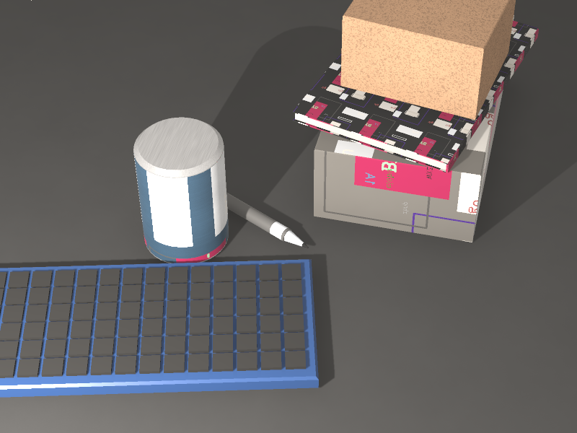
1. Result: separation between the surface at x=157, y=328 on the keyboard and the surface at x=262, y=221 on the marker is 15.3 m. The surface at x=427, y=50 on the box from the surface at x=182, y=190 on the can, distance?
23.6 cm
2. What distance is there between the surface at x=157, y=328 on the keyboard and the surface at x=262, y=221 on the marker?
I think there's been a mix-up: it looks like 15.3 cm, not 15.3 m.
